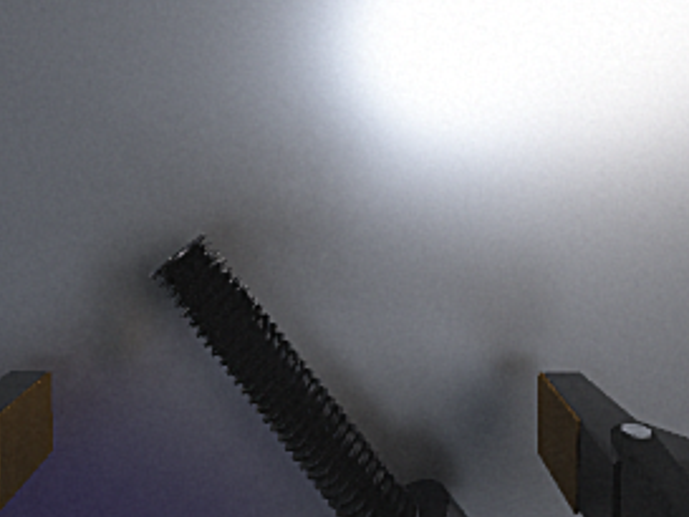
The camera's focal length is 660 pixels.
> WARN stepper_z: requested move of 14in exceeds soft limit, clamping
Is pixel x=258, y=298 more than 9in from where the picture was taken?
Nope
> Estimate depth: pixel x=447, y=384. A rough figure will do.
7in
